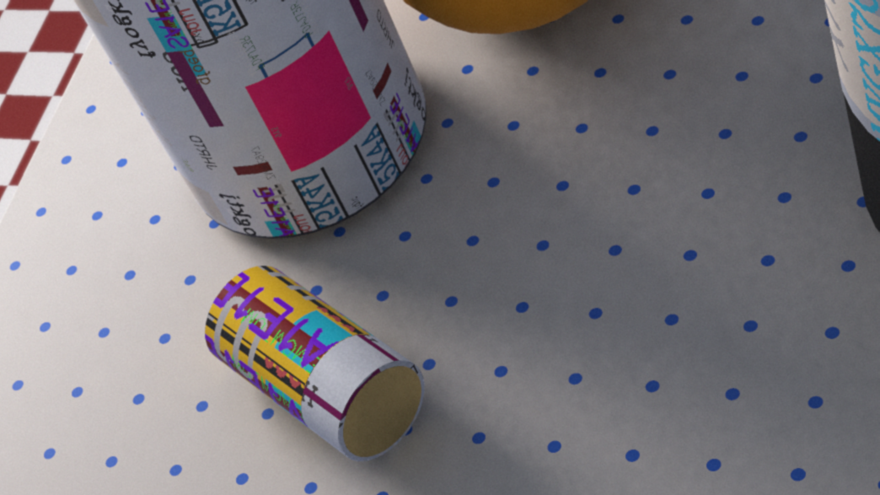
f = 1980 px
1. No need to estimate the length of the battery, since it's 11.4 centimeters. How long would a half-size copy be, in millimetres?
57 mm
